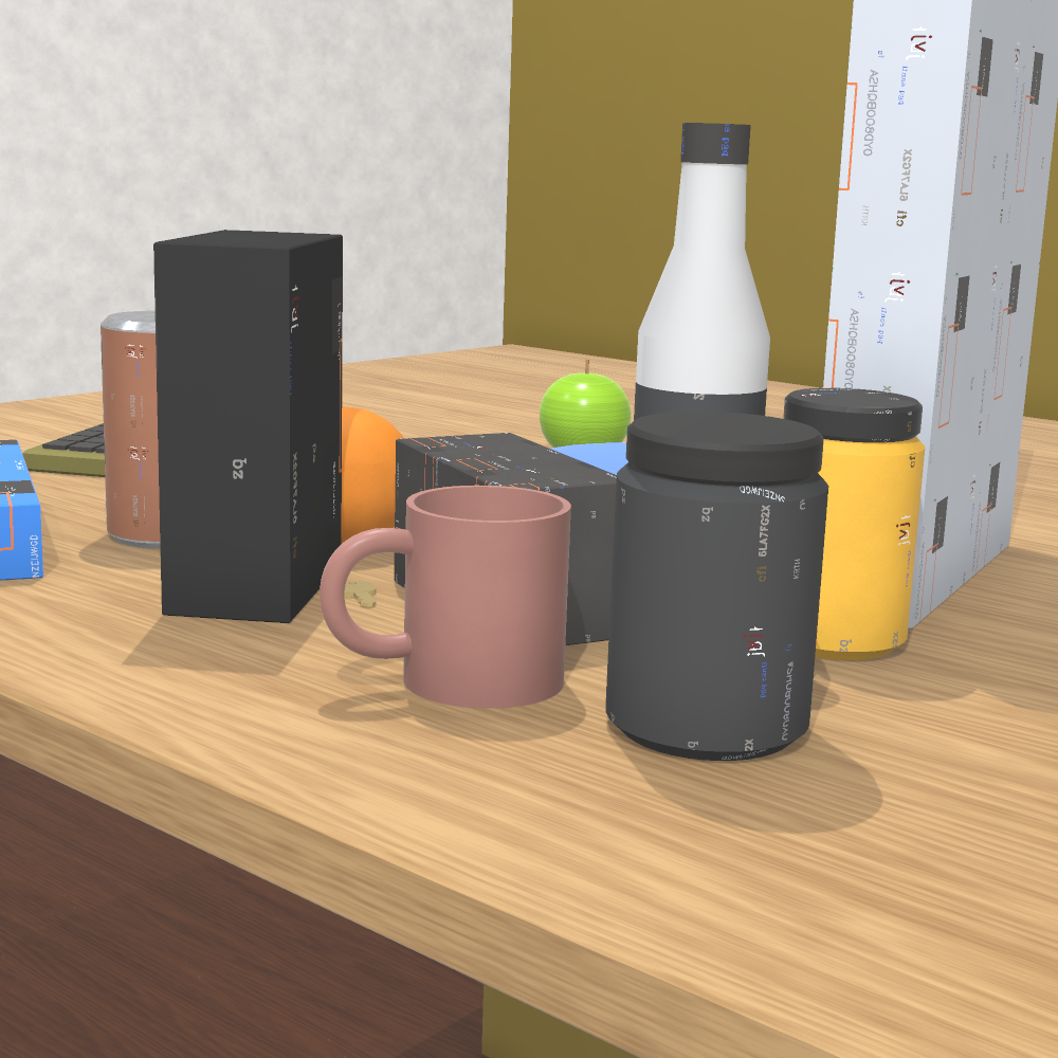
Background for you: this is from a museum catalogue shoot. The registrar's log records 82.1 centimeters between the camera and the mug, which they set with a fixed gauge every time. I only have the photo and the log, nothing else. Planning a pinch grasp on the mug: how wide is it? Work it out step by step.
Distance ~ 82.1 cm (from the question)
Edge pixels: (319, 590), (566, 600)
Size in pixels = sqrt((566 - 319)**2 + (600 - 590)**2) = 247 px
Focal length ~ 1590 px
Actual size = distance * size in pixels / focal length = 82.1 * 247 / 1590 = 12.8 cm
